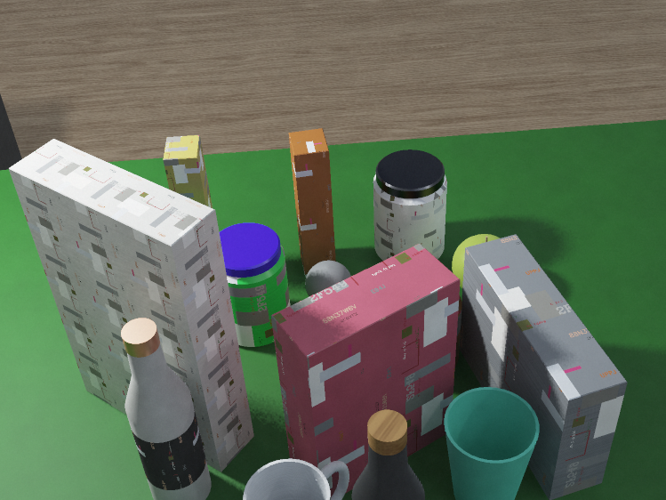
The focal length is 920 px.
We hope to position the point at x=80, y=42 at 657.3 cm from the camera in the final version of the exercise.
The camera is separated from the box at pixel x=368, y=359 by 81.1 cm.
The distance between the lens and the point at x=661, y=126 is 135.8 cm.
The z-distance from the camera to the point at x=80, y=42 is 311.8 cm.
